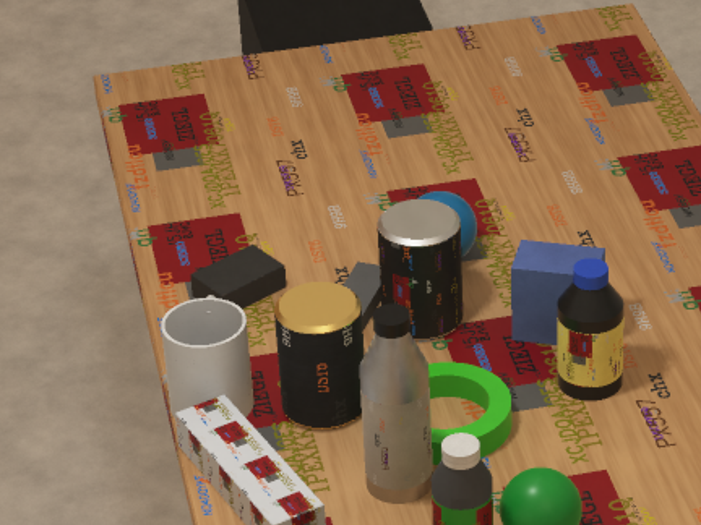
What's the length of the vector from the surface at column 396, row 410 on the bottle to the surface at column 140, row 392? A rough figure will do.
1.4 m.

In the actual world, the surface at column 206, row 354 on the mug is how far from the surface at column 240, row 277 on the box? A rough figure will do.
0.2 m.

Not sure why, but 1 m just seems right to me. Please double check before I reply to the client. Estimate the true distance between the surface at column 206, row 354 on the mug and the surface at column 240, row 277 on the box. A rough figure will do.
0.2 m.

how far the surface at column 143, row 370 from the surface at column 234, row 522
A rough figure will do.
1.4 m.

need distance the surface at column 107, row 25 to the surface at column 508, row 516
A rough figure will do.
2.4 m.

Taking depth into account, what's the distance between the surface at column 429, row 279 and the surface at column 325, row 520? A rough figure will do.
0.3 m.

